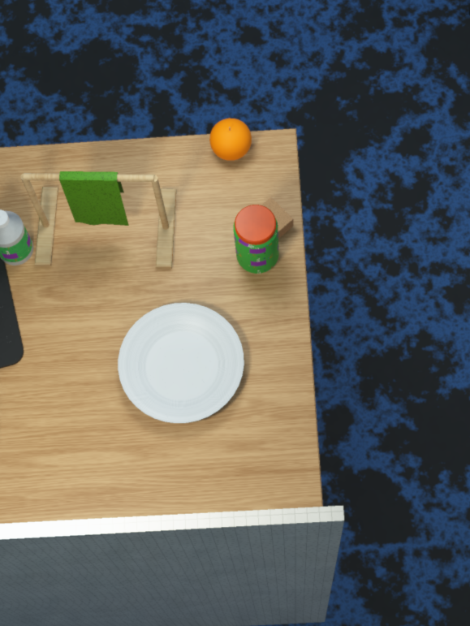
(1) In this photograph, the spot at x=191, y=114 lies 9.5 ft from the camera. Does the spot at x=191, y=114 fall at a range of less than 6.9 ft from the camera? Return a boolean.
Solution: False
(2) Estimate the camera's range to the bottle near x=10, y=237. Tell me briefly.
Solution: 6.6 ft.
